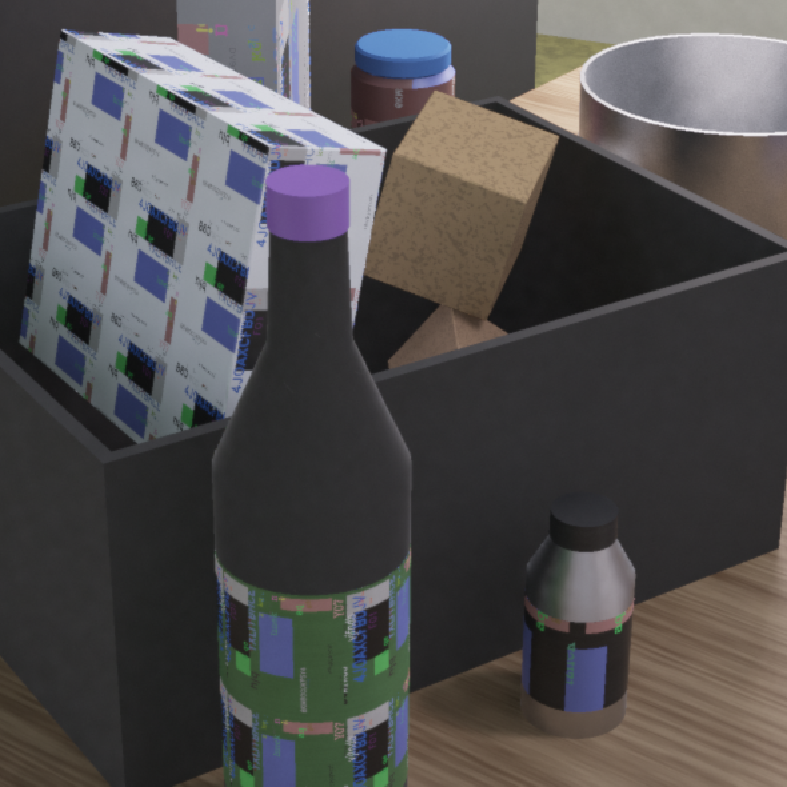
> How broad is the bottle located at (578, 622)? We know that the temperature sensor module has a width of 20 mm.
48 mm
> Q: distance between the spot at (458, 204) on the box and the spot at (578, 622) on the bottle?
234 mm
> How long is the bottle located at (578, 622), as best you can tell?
114 mm
